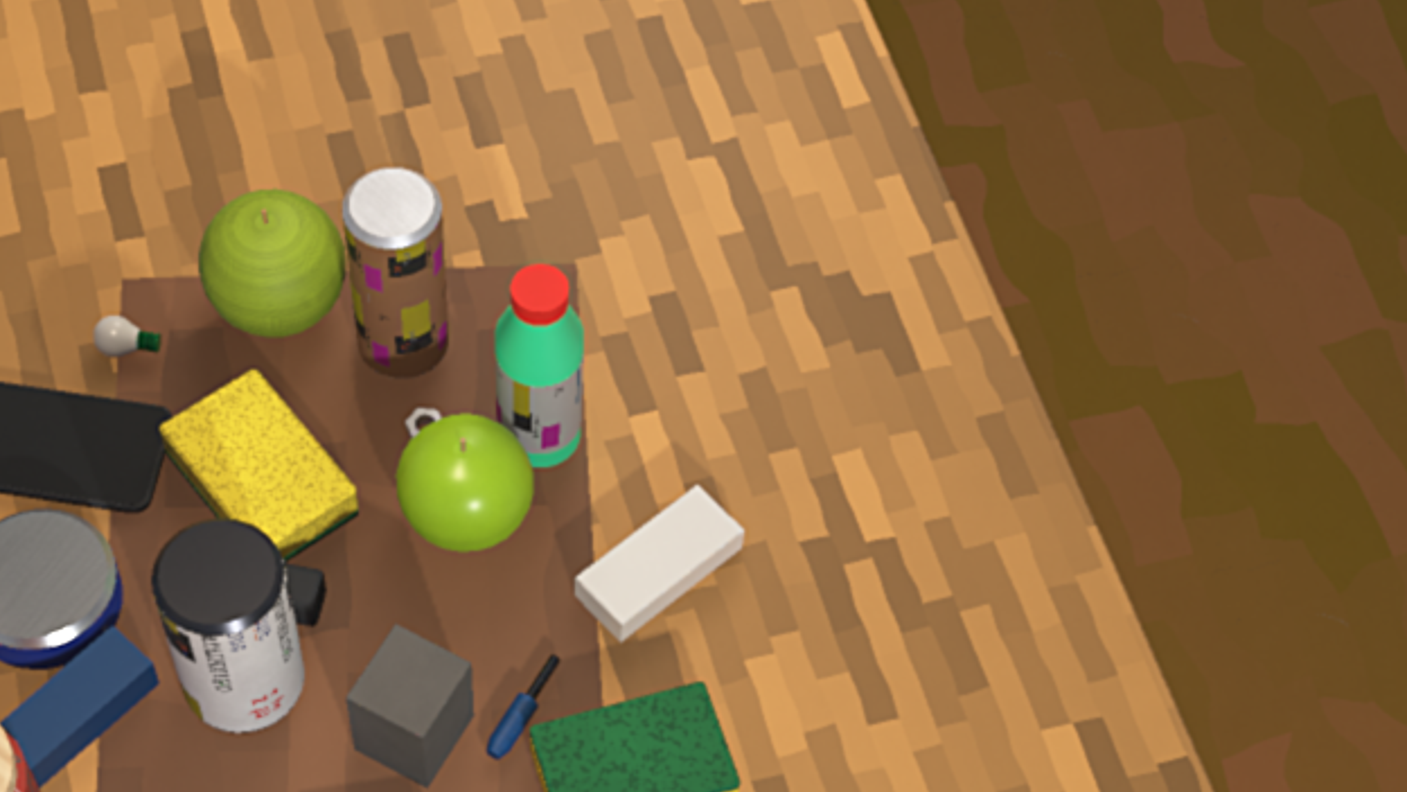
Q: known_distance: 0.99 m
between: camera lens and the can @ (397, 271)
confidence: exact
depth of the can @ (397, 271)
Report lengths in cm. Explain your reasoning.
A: Distance from the camera ≈ 99.0 cm (from the question)
Answer: 99.0 cm
